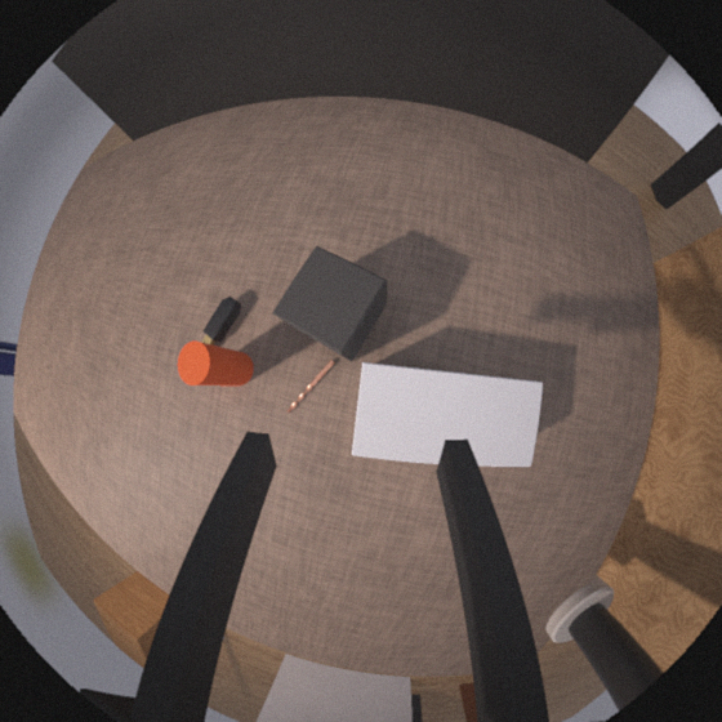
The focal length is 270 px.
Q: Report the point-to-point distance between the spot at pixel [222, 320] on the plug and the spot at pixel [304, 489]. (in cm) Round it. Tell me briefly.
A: approx 14 centimeters
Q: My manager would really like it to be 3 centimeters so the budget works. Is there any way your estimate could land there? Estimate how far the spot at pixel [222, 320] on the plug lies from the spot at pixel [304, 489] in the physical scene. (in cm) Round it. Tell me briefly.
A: It's about 14 centimeters.
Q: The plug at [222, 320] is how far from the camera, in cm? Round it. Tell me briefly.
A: Approximately 19 centimeters.
